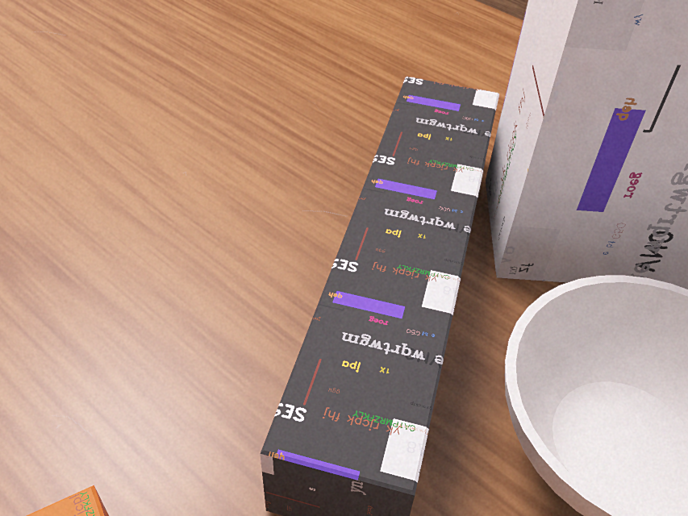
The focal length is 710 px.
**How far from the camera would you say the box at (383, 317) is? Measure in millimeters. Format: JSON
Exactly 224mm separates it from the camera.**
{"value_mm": 224}

